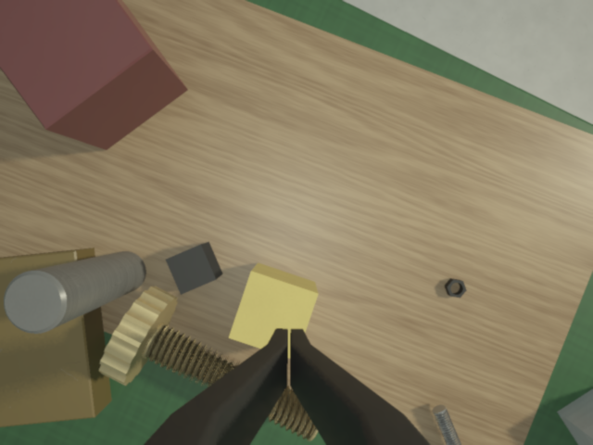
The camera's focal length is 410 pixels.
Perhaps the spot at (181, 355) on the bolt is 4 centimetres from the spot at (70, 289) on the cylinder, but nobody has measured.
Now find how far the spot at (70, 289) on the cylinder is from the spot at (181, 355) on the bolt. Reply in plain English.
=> Approximately 7 centimetres.
